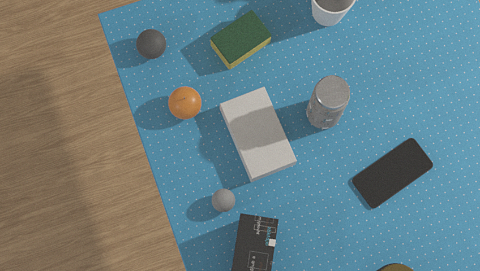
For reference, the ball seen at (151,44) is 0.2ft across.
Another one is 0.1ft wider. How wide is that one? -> 0.3ft
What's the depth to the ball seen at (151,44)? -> roughly 6.7ft
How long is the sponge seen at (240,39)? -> roughly 0.4ft
